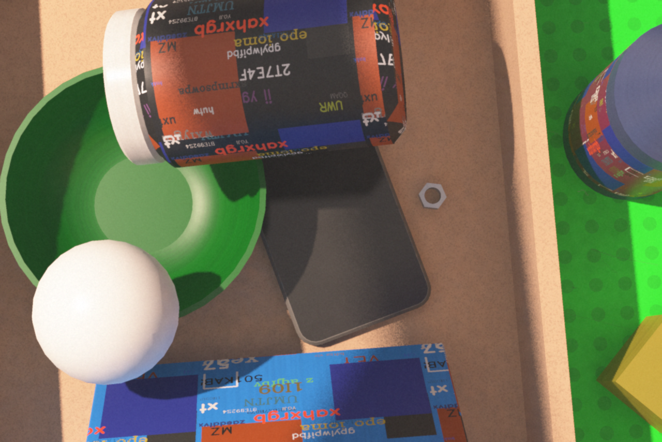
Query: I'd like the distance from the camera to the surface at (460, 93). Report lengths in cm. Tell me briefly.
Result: Depth: 70.7 cm.
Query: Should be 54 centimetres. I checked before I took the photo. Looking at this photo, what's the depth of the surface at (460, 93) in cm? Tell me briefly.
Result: 54 cm from the camera.
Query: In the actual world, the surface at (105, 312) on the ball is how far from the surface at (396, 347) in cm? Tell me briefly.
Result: I get 12.4 cm.
